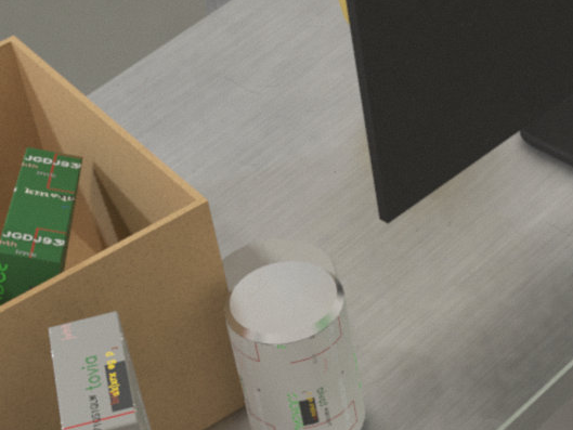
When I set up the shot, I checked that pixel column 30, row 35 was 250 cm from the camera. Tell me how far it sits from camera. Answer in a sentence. The depth is 250 cm.
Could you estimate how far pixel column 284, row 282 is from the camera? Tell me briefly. 86.3 cm.
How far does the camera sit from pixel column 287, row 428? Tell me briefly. 87.1 cm.
